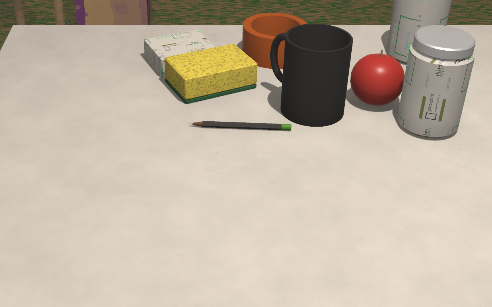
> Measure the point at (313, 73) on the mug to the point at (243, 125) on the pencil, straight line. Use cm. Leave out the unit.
11.1
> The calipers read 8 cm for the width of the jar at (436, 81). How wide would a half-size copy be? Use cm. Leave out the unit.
4
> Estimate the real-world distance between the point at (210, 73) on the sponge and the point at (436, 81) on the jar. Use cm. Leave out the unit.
30.7
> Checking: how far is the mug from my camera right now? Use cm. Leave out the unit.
90.1
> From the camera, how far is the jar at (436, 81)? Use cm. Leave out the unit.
87.7
